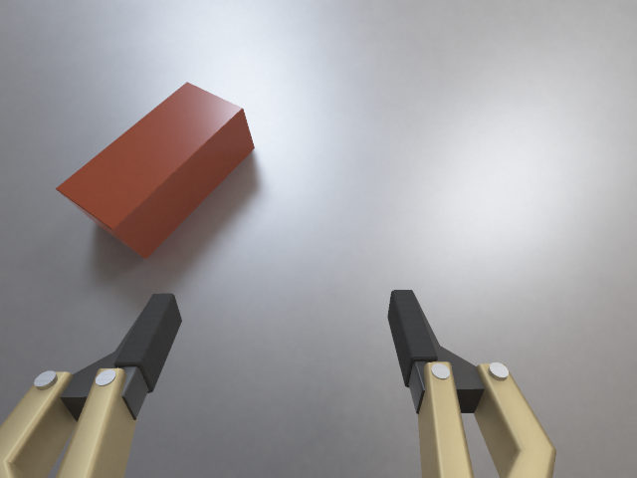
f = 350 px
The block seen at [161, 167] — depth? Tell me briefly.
Roughly 214 millimetres.
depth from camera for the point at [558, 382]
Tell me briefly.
The point at [558, 382] sits about 183 millimetres away.
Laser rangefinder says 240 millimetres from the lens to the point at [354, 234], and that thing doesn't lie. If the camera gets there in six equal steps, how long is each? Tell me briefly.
Going by the figure you gave, it's 40 millimetres.
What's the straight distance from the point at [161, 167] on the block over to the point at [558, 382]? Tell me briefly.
I get 265 millimetres.
